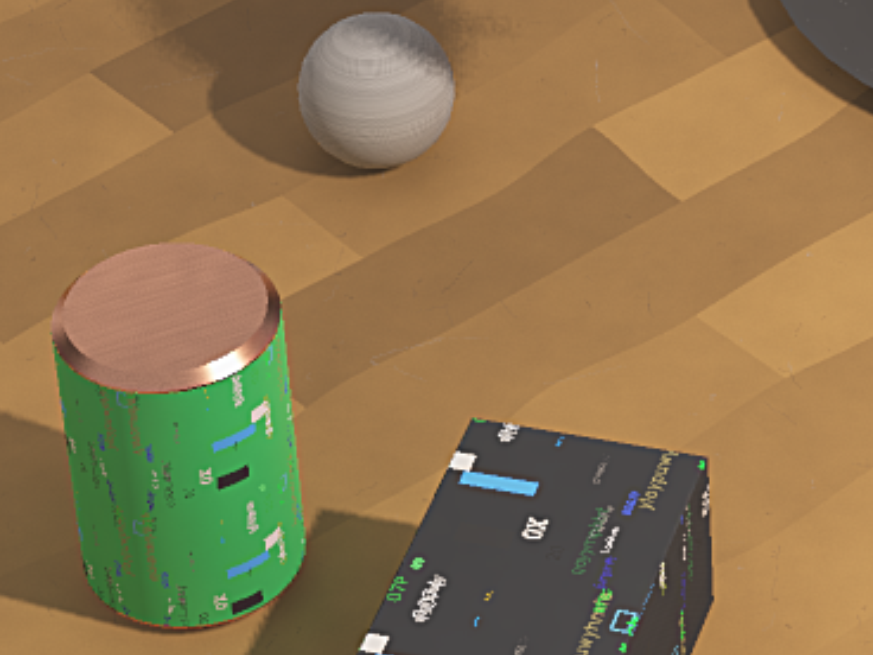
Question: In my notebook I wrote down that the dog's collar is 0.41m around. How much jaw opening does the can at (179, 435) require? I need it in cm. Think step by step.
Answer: Distance ≈ 171.9 cm
Opposite edges: (68, 449), (292, 421)
Span in pixels = √((292 − 68)² + (449 − 421)²) = 226 px
Focal length ≈ 5330 px
Physical span = distance × span in pixels / focal length = 171.9 × 226 / 5330 = 7.3 cm
